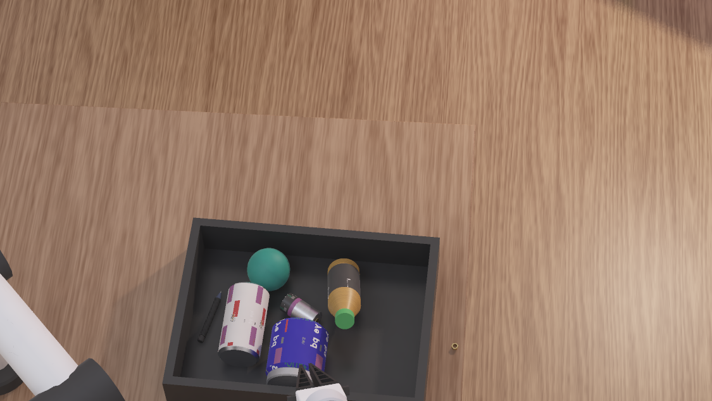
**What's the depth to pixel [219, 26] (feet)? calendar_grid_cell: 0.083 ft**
13.1 ft.

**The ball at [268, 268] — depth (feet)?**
9.4 ft.

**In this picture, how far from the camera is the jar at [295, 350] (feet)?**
9.1 ft.

